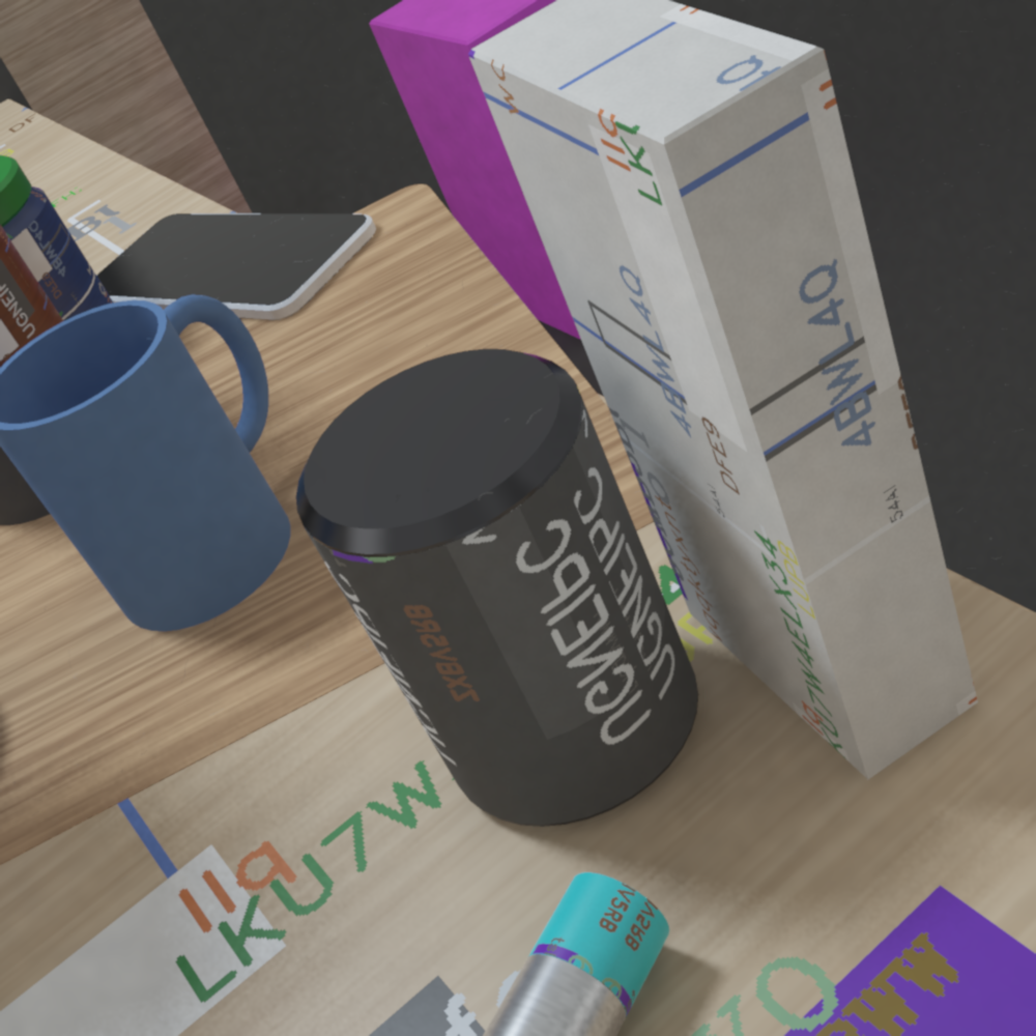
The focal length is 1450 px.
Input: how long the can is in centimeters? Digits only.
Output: 12.6
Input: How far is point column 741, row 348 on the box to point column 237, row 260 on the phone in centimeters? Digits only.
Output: 47.5
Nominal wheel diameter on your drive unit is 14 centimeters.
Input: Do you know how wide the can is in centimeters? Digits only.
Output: 7.1
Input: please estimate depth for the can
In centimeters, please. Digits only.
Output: 33
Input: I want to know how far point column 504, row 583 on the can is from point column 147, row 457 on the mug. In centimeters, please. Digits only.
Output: 18.9
